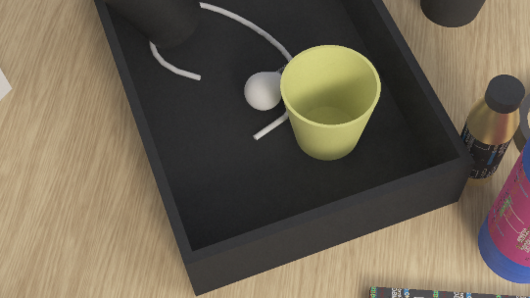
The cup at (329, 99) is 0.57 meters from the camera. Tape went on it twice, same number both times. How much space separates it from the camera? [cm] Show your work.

Depth = 57.0 cm (your figure)
So the depth is 57.0 cm.
